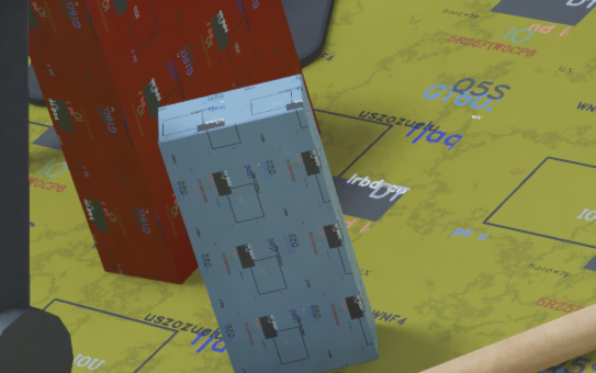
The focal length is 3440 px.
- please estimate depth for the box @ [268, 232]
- 2.02 metres
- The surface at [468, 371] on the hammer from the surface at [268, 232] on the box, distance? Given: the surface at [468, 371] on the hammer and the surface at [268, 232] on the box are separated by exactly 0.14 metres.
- 0.14 metres
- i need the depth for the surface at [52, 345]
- 1.93 metres
